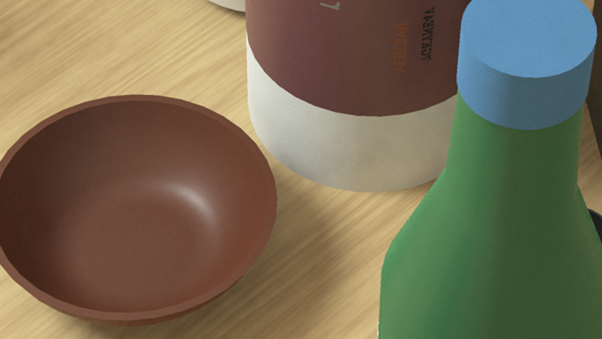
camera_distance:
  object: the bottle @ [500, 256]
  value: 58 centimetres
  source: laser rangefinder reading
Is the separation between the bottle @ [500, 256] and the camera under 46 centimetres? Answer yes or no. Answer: no
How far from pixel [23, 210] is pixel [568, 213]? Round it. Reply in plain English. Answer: In the real scene, pixel [568, 213] and pixel [23, 210] are separated by 31 centimetres, point to point.
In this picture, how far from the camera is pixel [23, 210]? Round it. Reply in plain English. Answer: The distance from the camera to pixel [23, 210] is 83 centimetres.
